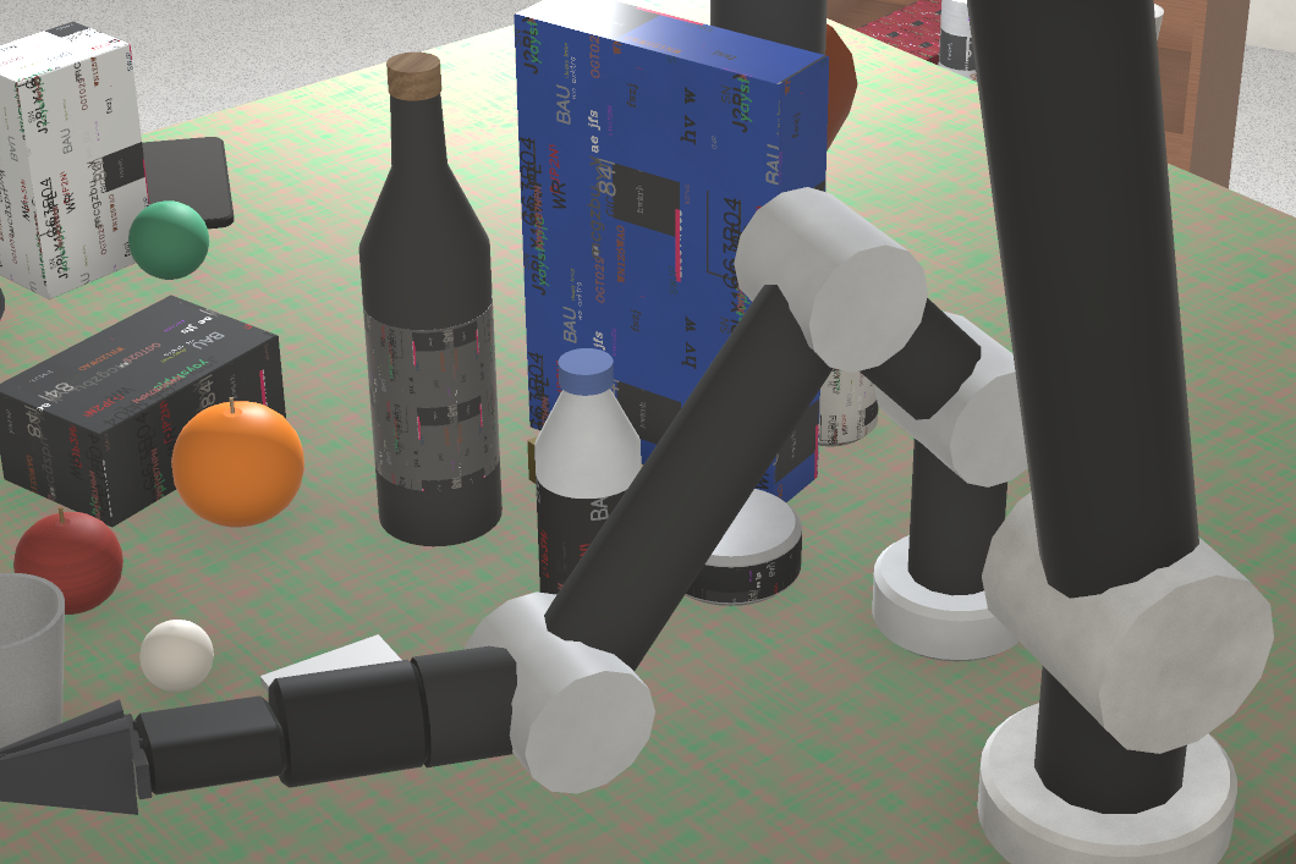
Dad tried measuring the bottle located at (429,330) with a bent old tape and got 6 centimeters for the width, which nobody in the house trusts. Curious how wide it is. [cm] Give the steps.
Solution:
Depth ≈ 147.2 cm
Endpoints: (364, 302), (492, 295)
Span in the image = √((492 − 364)² + (302 − 295)²) = 128 px
Focal length ≈ 2520 px
Real span = depth × span in the image / focal length = 147.2 × 128 / 2520 = 7.5 cm
